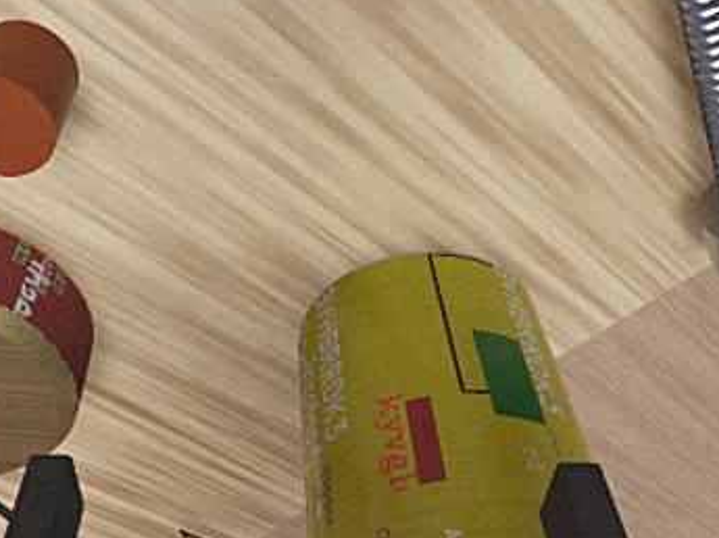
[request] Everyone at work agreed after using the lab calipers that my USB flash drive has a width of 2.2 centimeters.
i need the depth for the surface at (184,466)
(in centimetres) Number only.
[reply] 28.9
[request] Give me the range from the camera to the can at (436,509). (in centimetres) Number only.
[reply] 16.3
